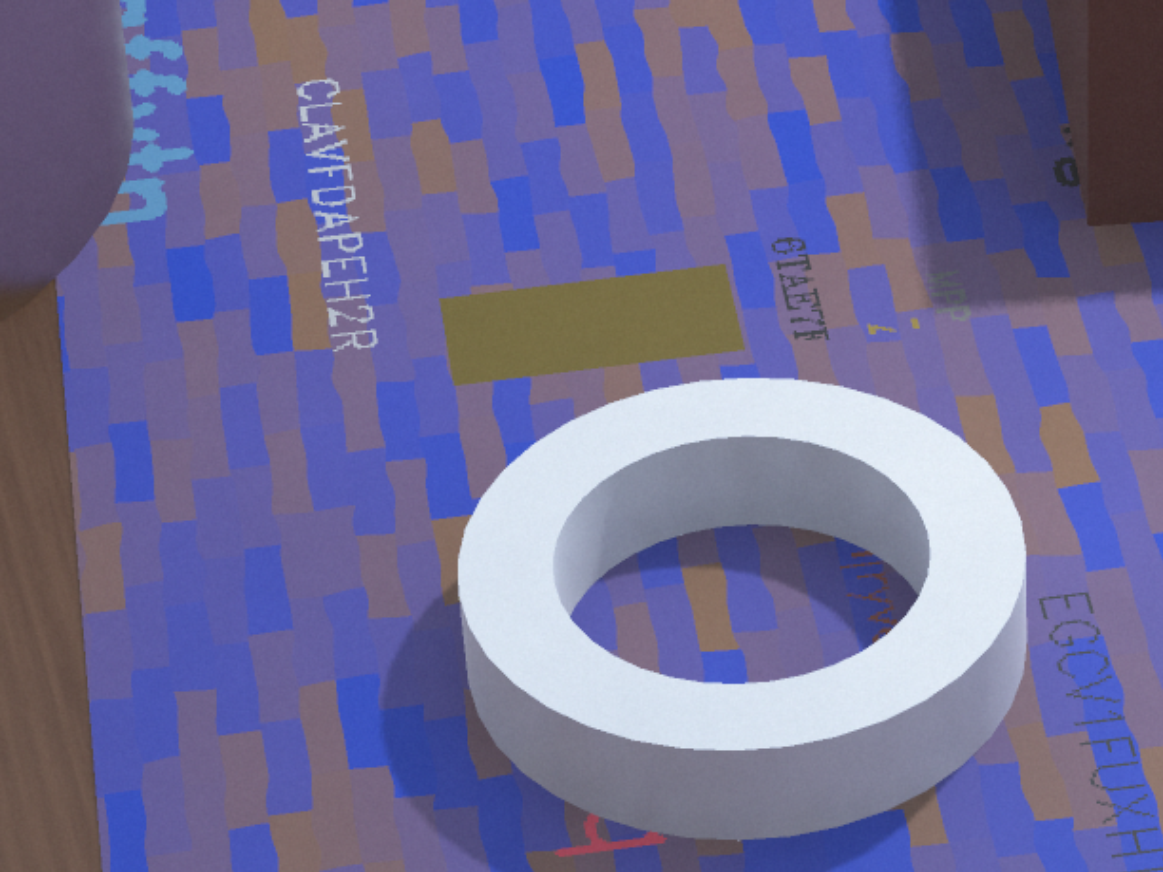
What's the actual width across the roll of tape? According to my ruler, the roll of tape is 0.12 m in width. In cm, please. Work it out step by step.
Actual span ≈ 12.0 cm (your figure)
So the width is 12.0 cm.
